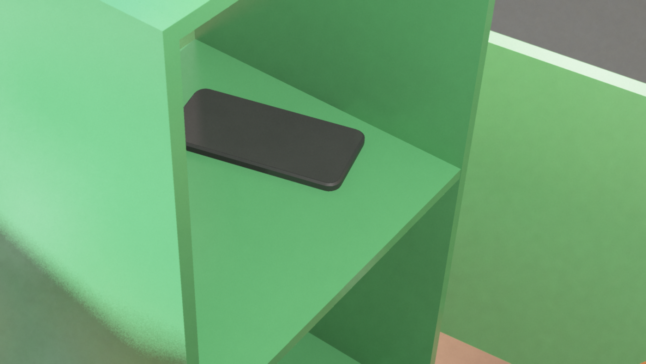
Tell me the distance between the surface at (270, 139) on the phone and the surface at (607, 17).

209.3 cm

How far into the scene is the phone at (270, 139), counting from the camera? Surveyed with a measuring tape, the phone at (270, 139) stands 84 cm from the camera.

84 cm

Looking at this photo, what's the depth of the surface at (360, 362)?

106 cm

